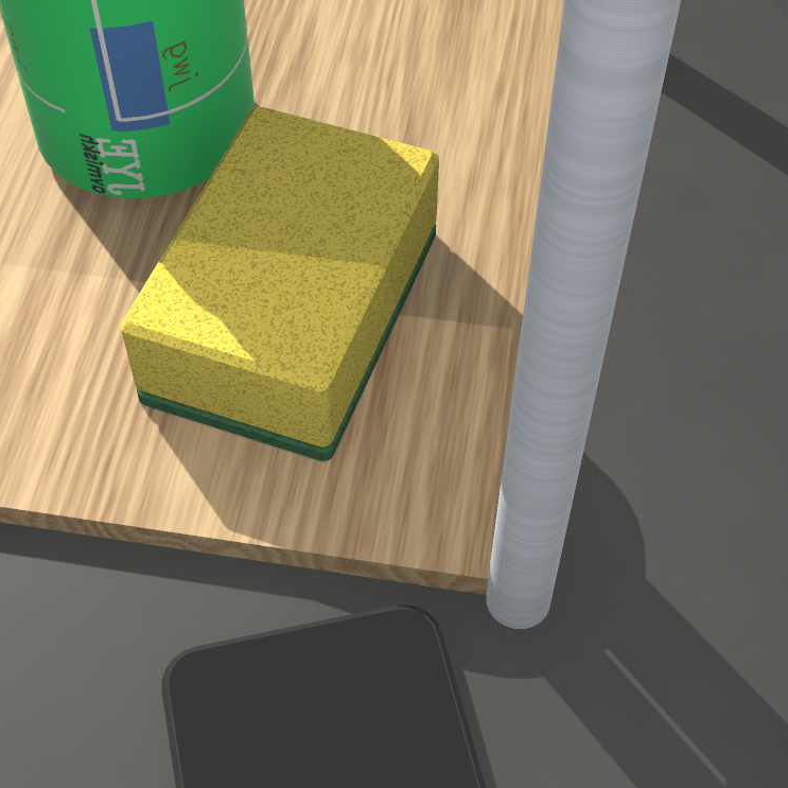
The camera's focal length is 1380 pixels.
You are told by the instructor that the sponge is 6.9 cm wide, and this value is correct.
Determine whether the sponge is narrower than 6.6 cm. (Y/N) N.
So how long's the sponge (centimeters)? 9.9 cm.
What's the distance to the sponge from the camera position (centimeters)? 38.4 cm.
